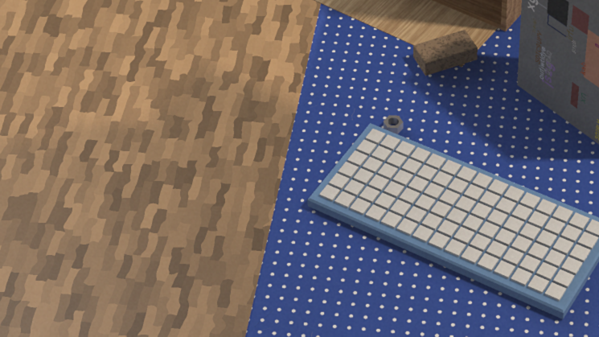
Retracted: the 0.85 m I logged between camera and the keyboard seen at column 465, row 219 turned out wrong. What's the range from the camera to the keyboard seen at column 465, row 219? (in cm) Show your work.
Physical span ≈ 30.1 cm
Edge pixels: (339, 161), (591, 273)
Apparent span = √((591 - 339)² + (273 - 161)²) = 276 px
Focal length ≈ 1580 px
Depth = focal length · physical span / apparent span = 1580 · 30.1 / 276 = 172.3 cm
